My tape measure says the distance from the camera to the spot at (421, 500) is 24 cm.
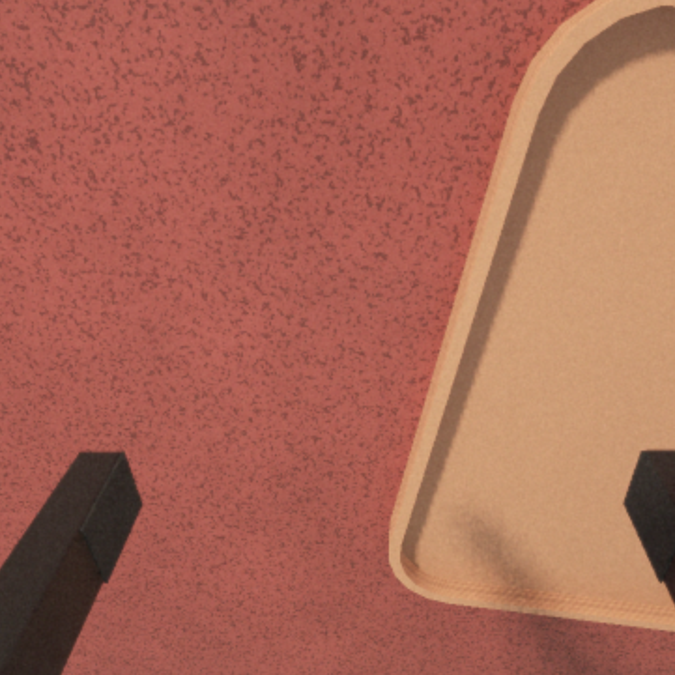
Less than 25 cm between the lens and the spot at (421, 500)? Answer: Yes.
